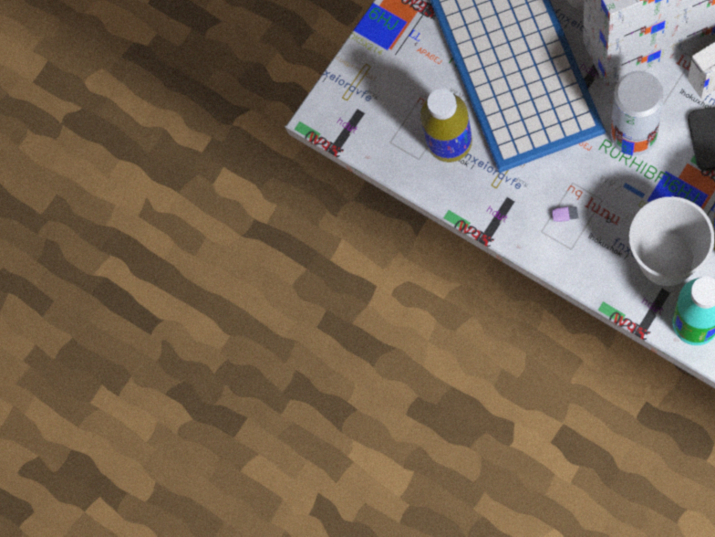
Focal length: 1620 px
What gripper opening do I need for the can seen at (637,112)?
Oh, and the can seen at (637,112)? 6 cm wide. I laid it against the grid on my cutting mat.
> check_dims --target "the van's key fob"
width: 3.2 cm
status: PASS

6 cm

